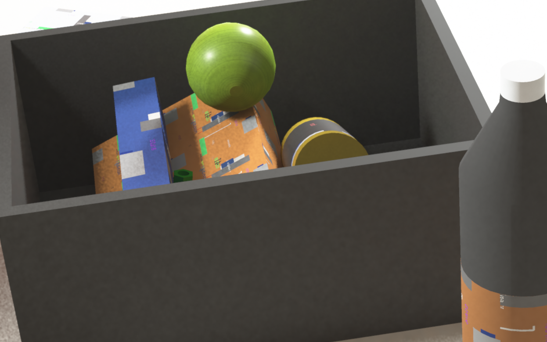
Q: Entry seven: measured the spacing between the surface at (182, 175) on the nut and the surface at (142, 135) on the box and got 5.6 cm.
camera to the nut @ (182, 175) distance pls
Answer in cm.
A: The camera is 157.5 cm from the nut @ (182, 175).
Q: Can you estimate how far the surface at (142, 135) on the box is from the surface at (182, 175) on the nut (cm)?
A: I get 5.6 cm.
